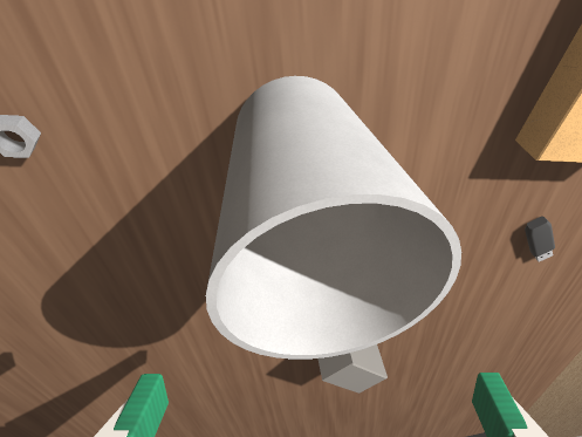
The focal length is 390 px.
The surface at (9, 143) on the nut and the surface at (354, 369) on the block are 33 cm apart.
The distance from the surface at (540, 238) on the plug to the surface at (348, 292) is 24.5 cm.
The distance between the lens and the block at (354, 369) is 38.5 cm.
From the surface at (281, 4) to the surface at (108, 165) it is 14.4 cm.
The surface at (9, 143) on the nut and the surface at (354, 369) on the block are 33 cm apart.
